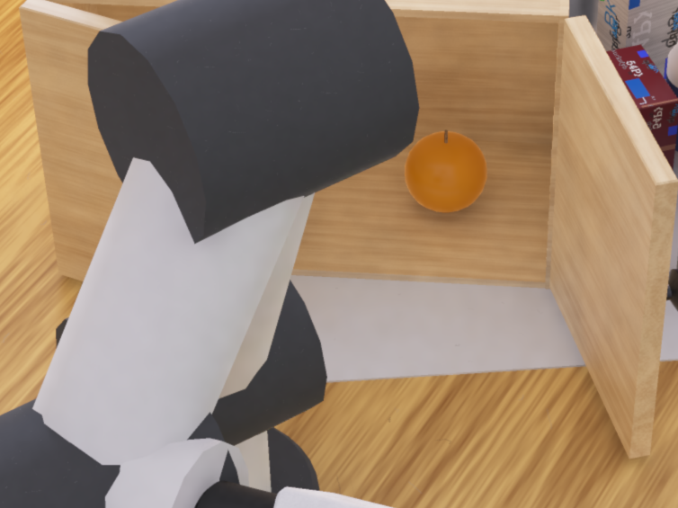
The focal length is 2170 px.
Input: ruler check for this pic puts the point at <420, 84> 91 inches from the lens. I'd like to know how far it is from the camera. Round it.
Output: 91 inches
